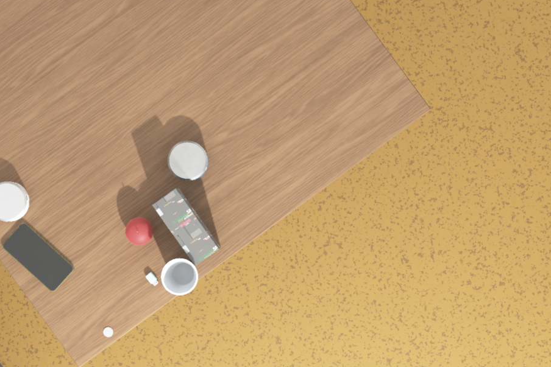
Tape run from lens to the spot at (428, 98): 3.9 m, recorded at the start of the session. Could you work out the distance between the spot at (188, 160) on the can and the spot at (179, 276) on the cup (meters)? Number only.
0.3
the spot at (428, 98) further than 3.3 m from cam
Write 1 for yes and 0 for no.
1
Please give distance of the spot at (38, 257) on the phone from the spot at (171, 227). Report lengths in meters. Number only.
0.37
